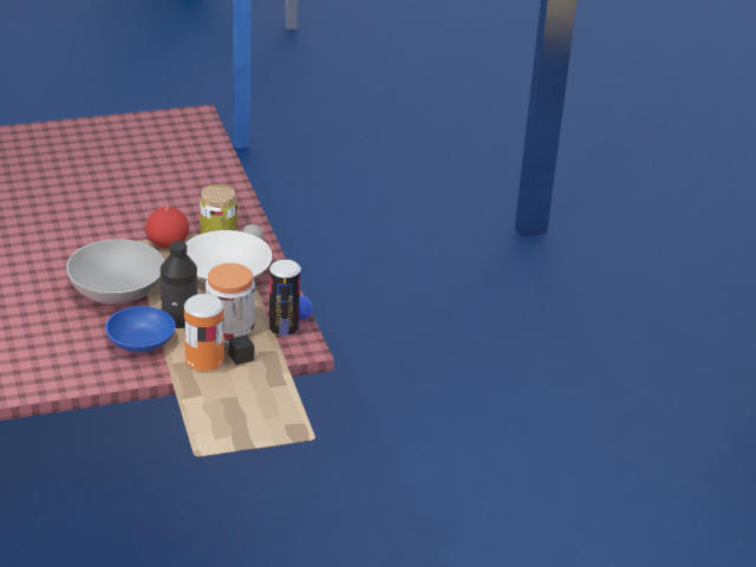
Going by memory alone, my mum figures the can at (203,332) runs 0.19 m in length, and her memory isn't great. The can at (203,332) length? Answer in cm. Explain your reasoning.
Depth ≈ 282.8 cm
Edges: (203, 294), (203, 371)
Size in the image = 371 - 294 = 77 px
Focal length ≈ 1660 px
Real size = depth × size in the image / focal length = 282.8 × 77 / 1660 = 13.1 cm
